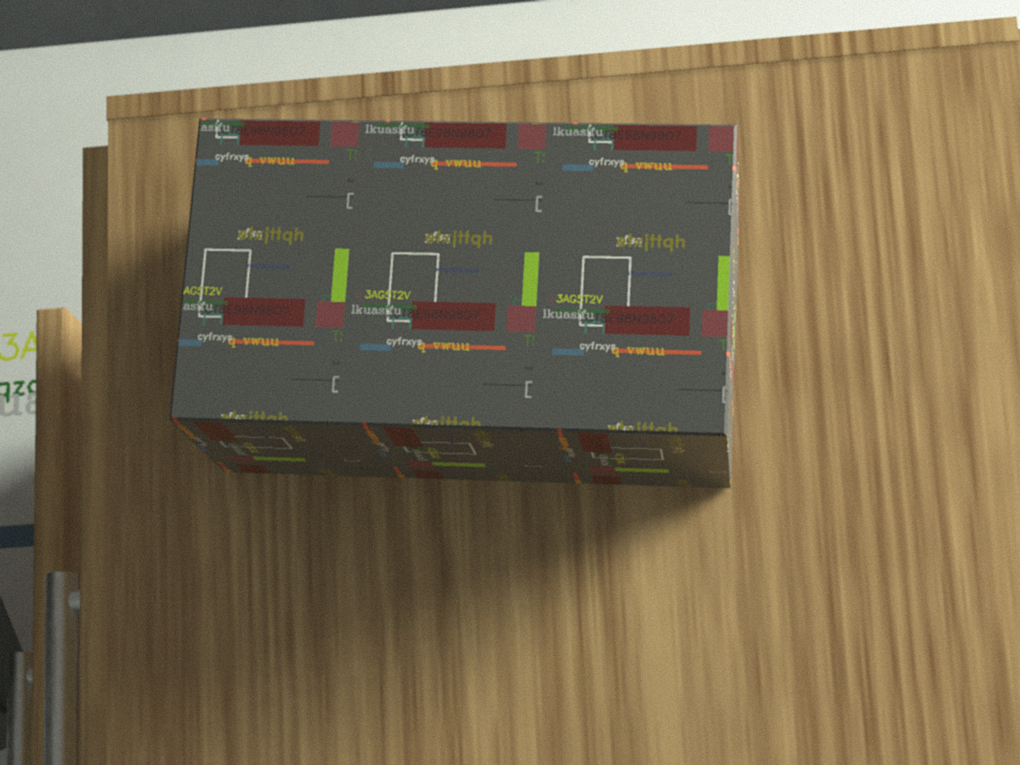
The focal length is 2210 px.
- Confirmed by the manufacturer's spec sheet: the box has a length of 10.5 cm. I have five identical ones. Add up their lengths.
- It works out to 52.5 cm.
